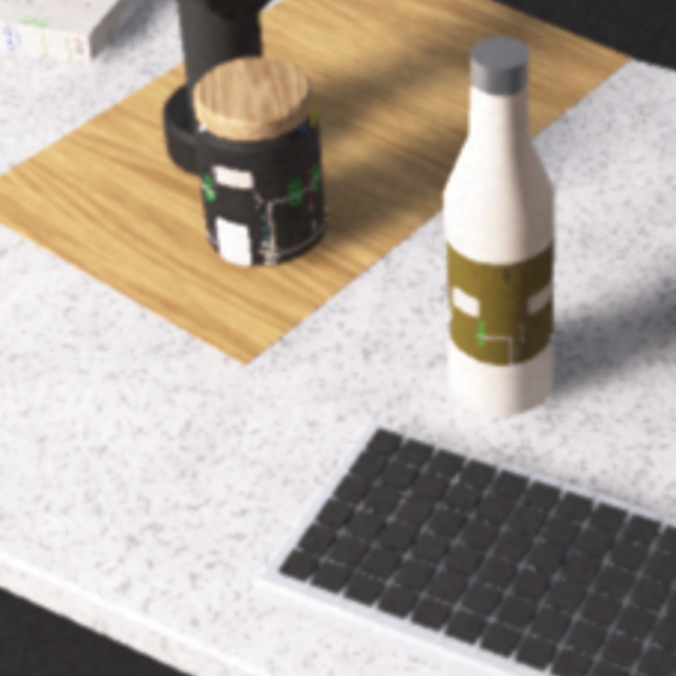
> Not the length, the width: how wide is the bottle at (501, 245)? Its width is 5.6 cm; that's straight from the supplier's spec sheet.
5.6 cm
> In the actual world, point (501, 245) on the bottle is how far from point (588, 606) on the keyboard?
19.1 cm
